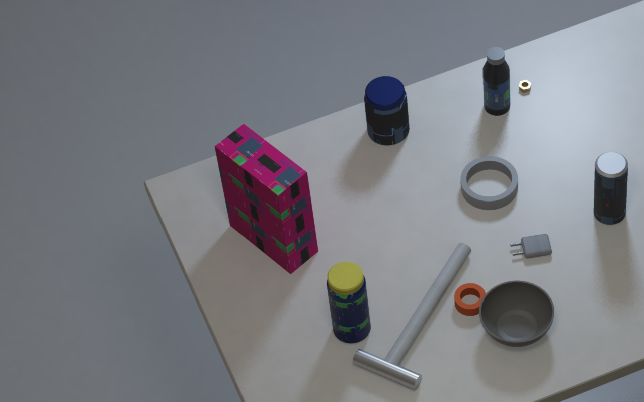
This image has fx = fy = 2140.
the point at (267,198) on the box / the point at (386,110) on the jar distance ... 0.3 m.
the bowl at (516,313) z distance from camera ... 3.4 m.
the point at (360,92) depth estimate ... 4.8 m.
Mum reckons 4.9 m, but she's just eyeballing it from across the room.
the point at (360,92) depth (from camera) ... 4.8 m.
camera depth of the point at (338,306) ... 3.3 m.
